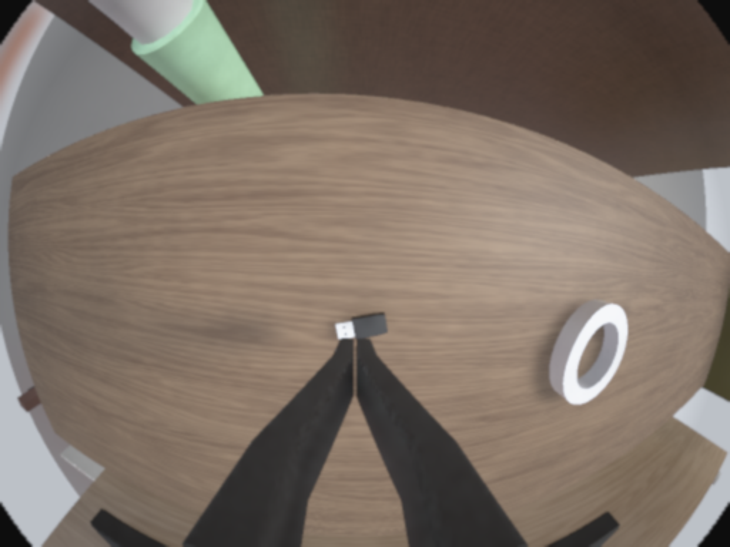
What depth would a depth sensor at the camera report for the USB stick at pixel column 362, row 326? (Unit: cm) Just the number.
18.7
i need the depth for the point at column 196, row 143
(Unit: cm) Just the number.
16.7
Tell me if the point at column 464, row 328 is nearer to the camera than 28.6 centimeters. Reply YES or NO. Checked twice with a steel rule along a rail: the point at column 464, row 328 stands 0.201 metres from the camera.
YES
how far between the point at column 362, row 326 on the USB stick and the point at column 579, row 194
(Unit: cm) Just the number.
23.8
